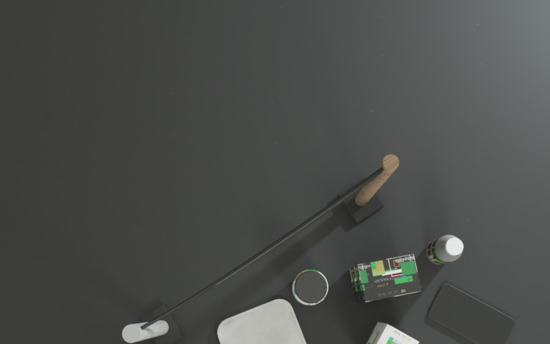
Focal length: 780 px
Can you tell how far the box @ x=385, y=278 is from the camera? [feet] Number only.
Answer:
4.4
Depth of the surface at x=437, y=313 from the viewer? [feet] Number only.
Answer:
4.8
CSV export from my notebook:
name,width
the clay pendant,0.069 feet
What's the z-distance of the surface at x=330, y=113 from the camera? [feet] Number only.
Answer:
5.1
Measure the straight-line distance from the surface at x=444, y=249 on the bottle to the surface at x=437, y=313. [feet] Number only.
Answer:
0.5
